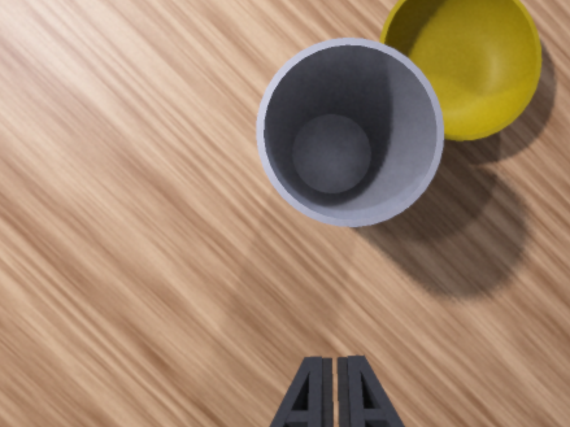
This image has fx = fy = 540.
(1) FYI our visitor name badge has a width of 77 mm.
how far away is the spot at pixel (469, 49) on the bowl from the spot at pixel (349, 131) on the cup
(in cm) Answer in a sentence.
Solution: A string stretched from the spot at pixel (349, 131) on the cup to the spot at pixel (469, 49) on the bowl would measure 9.1 centimetres.
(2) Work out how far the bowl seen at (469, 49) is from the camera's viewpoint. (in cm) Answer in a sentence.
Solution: The scene depth at the bowl seen at (469, 49) is 32.4 centimetres.
